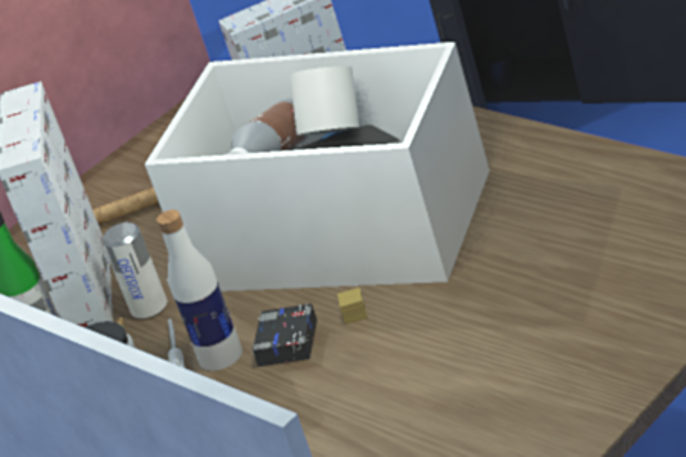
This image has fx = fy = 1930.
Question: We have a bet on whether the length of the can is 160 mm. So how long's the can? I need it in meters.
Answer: Around 0.14 metres, longest side.

